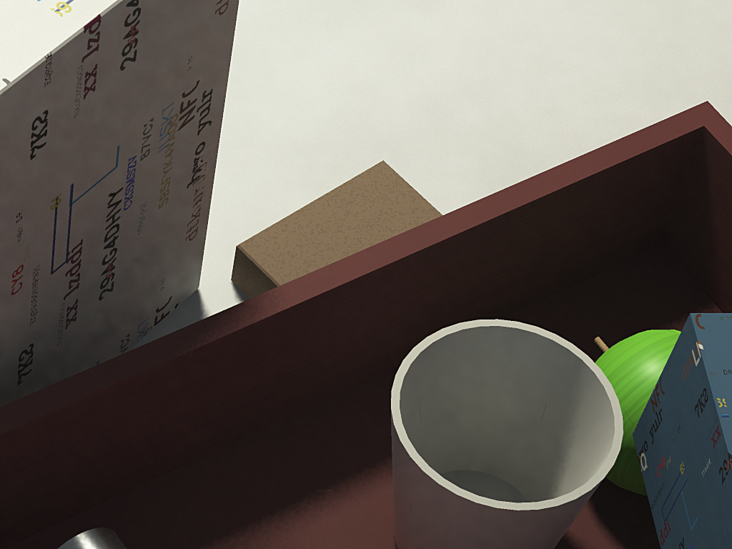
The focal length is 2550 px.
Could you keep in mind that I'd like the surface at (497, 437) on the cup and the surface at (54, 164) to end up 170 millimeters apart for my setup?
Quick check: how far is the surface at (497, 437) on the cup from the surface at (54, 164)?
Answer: ~209 millimeters
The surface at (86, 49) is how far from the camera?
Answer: ~800 millimeters
